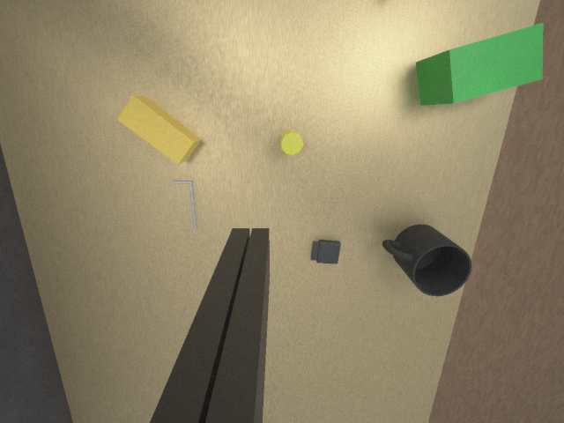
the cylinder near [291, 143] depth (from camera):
39.1 centimeters
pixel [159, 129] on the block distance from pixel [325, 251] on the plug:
30.7 centimeters
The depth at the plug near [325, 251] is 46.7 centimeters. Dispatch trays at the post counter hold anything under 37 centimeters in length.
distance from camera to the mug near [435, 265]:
47.6 centimeters
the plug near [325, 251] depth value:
46.7 centimeters
